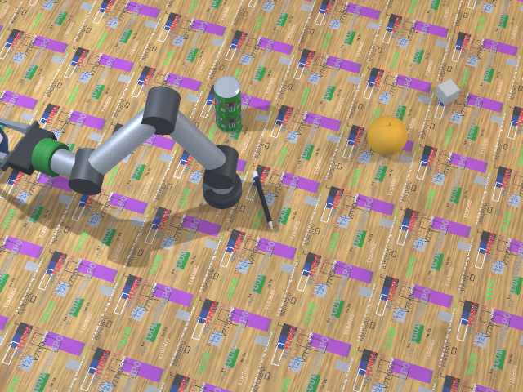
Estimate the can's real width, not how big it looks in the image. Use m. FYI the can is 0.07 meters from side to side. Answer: 0.07 meters.
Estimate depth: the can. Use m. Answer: 2.69 meters.
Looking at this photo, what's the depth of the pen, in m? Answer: 2.7 meters.
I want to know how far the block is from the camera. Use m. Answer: 2.84 meters.
